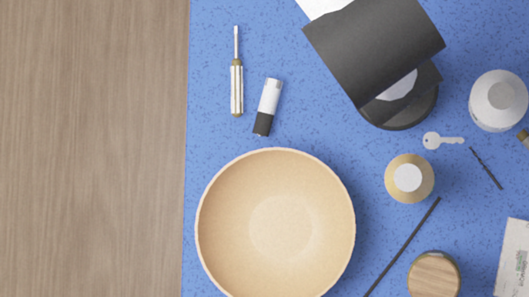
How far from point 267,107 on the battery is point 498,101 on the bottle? about 0.3 metres
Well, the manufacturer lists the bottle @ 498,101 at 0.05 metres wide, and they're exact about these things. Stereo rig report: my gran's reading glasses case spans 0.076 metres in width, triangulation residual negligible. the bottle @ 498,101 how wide 0.05 metres
